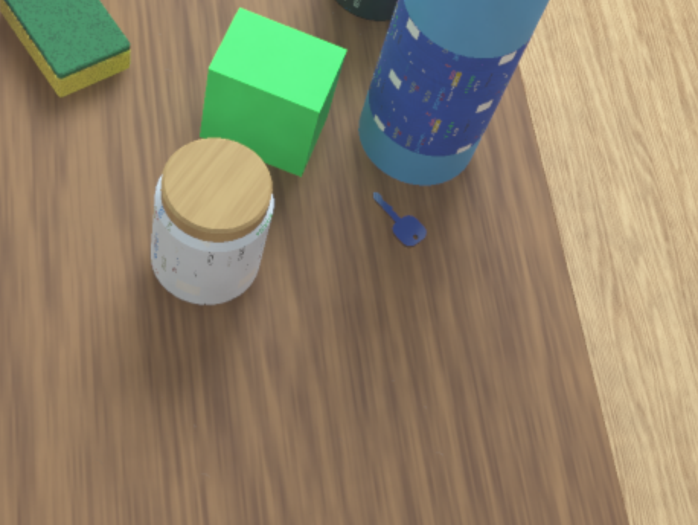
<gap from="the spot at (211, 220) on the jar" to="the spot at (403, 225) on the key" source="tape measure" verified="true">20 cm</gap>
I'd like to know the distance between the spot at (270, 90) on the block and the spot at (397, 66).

Measured point to point, the spot at (270, 90) on the block and the spot at (397, 66) are 9.2 cm apart.

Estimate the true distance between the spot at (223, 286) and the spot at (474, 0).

The segment joining the spot at (223, 286) and the spot at (474, 0) has a length of 26.5 cm.

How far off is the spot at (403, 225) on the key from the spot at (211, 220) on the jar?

From the spot at (211, 220) on the jar to the spot at (403, 225) on the key it is 20 cm.

